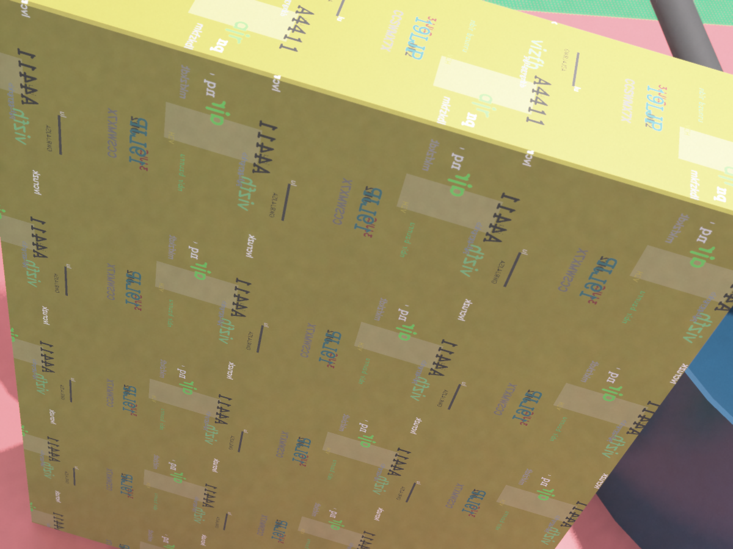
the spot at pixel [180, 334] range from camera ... 36 cm
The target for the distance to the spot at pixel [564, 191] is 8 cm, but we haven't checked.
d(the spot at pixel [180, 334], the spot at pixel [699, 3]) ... 237 cm
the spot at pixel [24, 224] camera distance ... 33 cm
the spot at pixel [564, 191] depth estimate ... 27 cm
